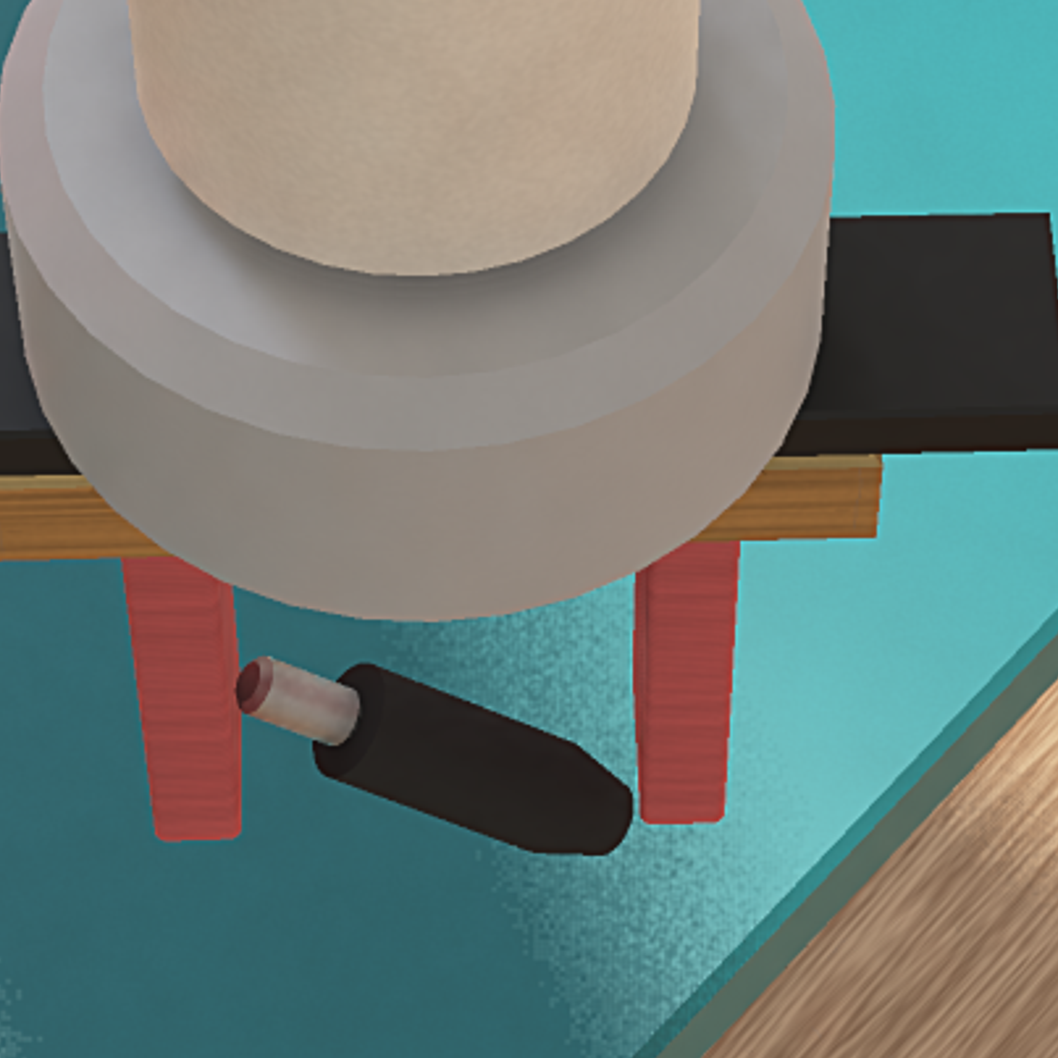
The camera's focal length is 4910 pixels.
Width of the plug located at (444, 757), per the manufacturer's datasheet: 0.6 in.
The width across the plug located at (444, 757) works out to 0.6 in.
